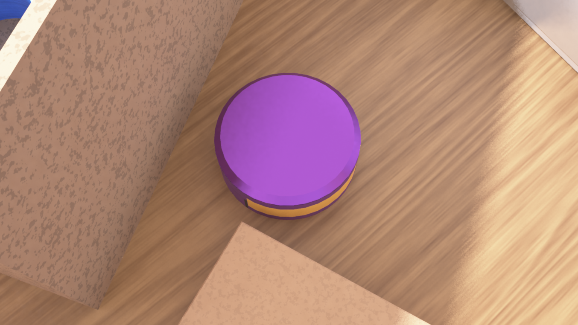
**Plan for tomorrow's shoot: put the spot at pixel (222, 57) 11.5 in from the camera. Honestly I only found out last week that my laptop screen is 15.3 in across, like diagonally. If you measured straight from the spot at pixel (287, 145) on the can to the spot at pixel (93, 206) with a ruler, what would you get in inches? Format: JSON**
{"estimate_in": 4.3}

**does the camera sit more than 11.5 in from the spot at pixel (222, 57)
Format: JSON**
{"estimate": true}

